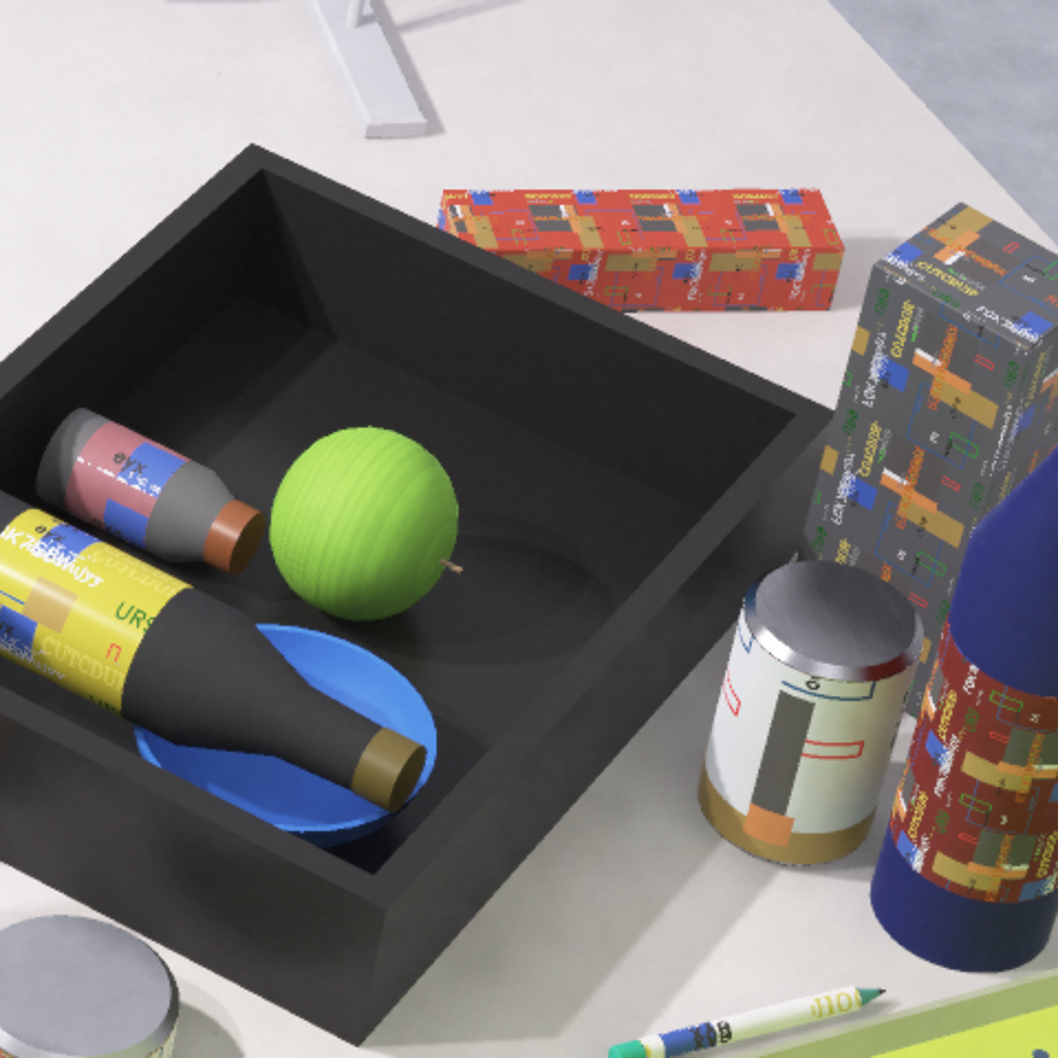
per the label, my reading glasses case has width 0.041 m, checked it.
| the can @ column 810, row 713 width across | 0.07 m |
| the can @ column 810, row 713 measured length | 0.13 m |
